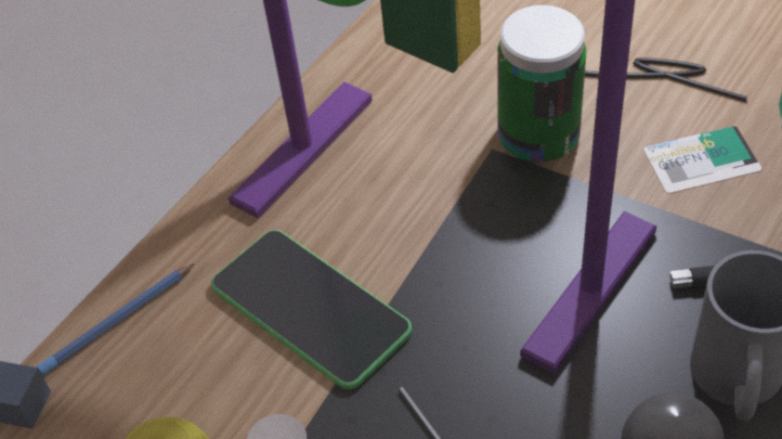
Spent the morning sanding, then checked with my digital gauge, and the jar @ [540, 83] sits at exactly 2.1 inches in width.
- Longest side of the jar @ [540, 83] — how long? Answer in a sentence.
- The true length of the jar @ [540, 83], not its pixel size, is 3.9 inches.
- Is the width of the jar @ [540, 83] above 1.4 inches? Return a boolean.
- true
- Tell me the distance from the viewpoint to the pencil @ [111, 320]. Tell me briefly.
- The depth at the pencil @ [111, 320] is 28.2 inches.
